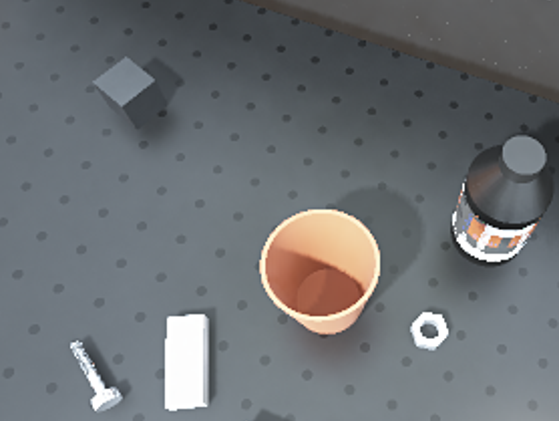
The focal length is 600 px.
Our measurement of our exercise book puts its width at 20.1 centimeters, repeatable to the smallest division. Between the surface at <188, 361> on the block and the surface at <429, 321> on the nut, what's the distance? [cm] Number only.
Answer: 18.7
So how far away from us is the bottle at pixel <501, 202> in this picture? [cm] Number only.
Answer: 40.2
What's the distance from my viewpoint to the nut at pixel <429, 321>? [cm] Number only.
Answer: 47.1
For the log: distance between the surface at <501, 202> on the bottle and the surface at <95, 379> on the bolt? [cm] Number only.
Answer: 32.5
